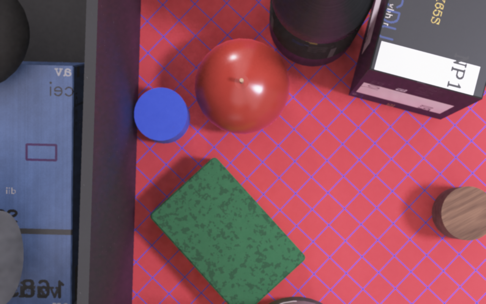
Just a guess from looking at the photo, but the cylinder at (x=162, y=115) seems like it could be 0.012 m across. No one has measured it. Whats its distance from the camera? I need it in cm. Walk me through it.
True span ≈ 3.8 cm
Edge pixels: (140, 97), (184, 133)
Span in pixels = √((184 − 140)² + (133 − 97)²) = 57 px
Focal length ≈ 1220 px
Distance = focal length × true span ÷ span in pixels = 1220 × 3.8 ÷ 57 = 81.3 cm
